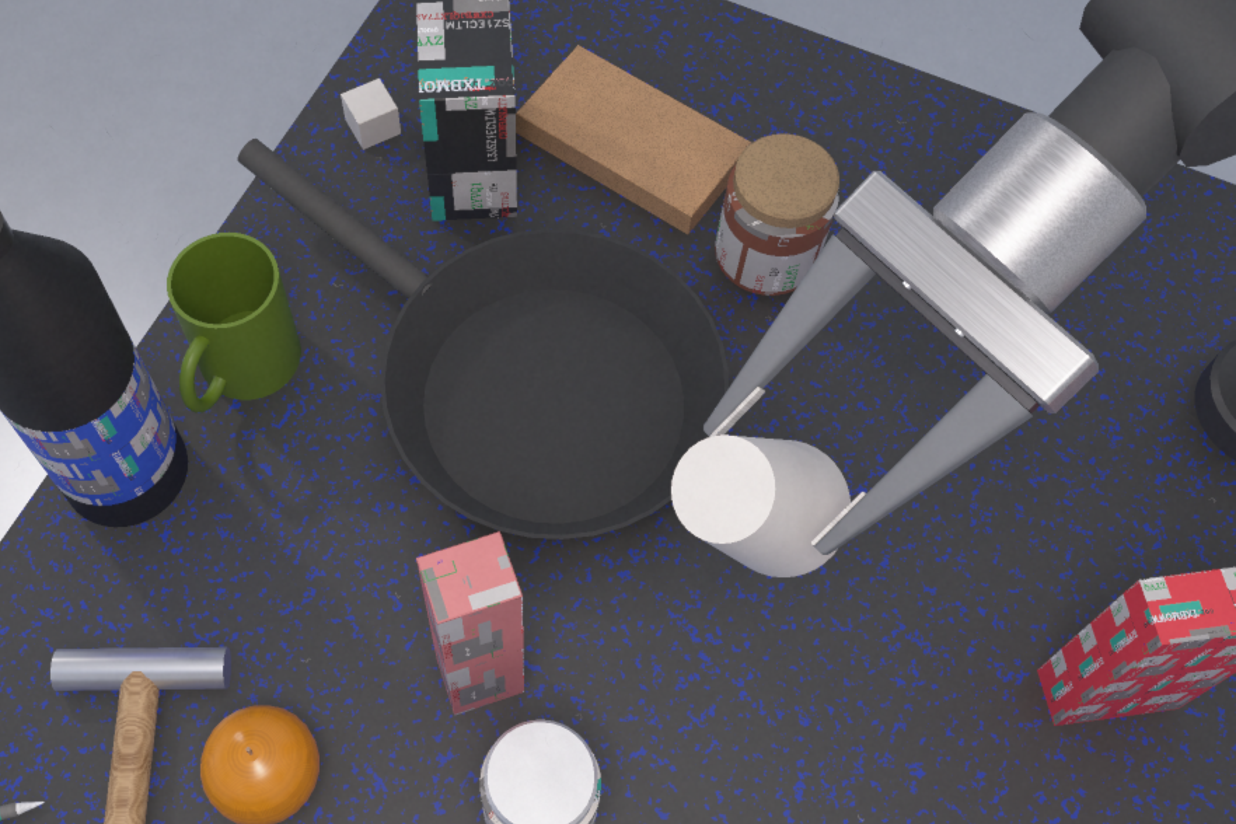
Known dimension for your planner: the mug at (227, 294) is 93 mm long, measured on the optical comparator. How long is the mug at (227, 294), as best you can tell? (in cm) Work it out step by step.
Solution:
Real span ≈ 9.3 cm (given)
There's nothing to calculate: the length is 9.3 cm.
